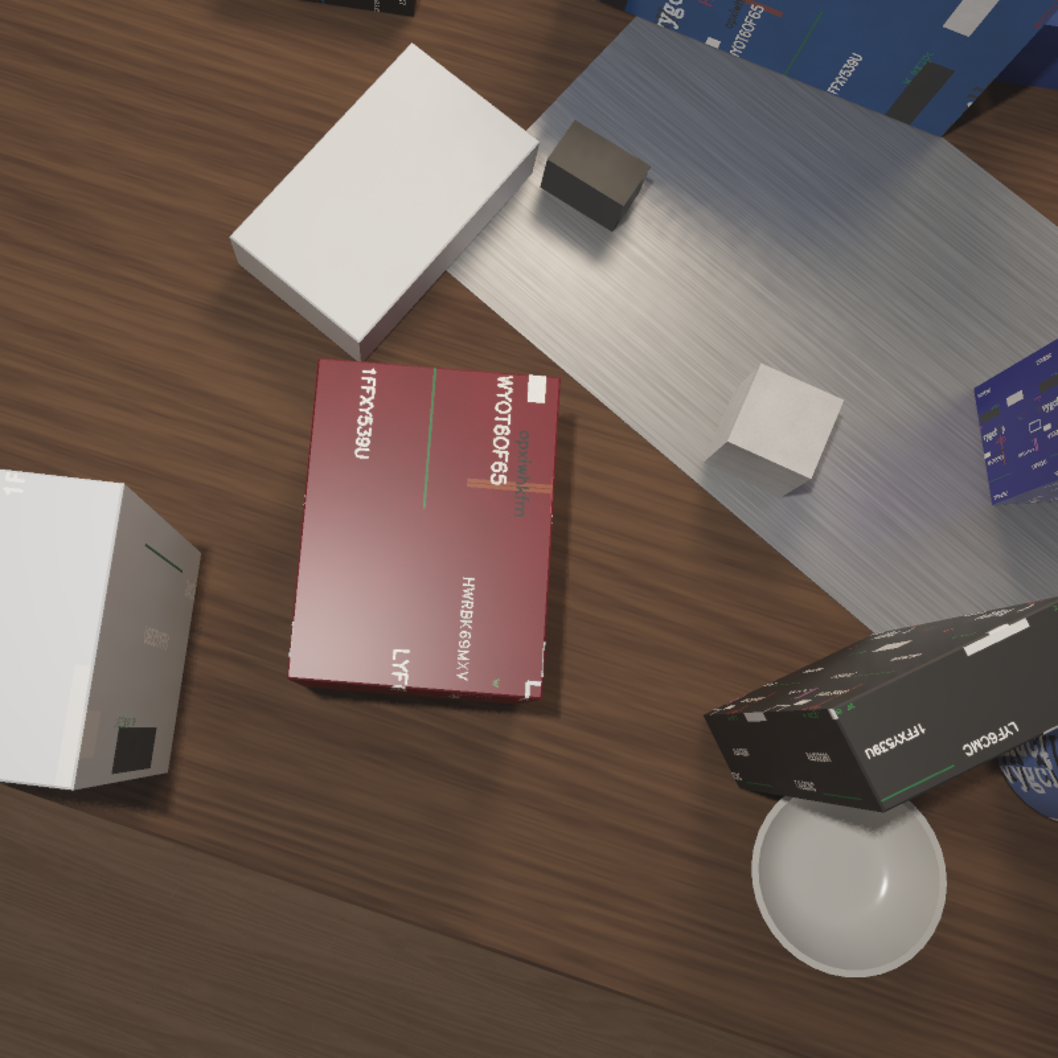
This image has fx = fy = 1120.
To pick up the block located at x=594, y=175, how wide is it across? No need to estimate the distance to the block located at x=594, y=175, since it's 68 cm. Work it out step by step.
Depth ≈ 68.0 cm (given)
Edge pixels: (554, 151), (633, 200)
Size in pixels = √((633 − 554)² + (200 − 151)²) = 93 px
True size = depth × size in pixels ÷ focal length = 68.0 × 93 ÷ 1120 = 5.6 cm
